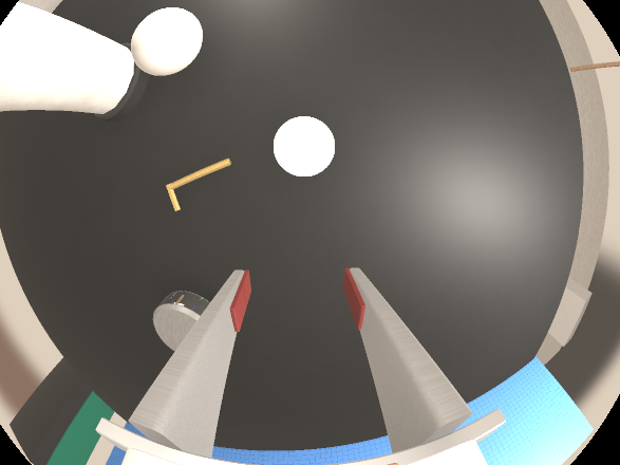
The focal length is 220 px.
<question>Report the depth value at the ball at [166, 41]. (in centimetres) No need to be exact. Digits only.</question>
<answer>10</answer>
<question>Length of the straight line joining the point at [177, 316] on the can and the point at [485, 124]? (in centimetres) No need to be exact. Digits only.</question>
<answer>39</answer>
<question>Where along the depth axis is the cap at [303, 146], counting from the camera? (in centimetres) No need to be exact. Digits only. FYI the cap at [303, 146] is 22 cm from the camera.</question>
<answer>22</answer>
